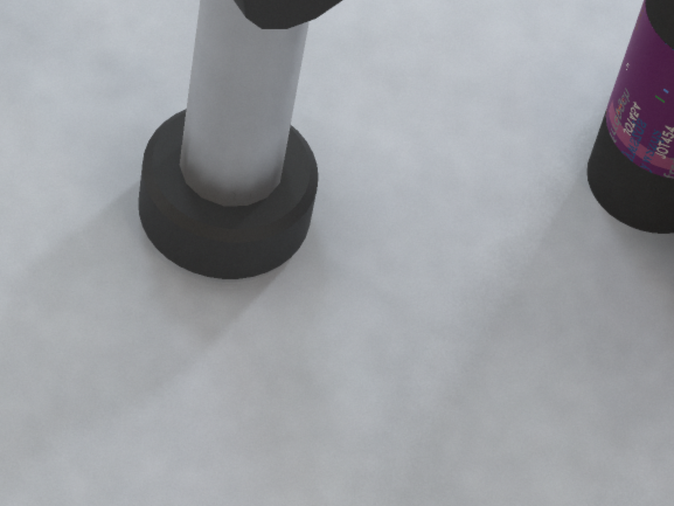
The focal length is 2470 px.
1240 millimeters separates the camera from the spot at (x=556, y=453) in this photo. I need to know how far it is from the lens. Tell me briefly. Based on your figure, 1240 millimeters.
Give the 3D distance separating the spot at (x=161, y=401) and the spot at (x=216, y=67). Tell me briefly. Straight line: 175 millimeters.
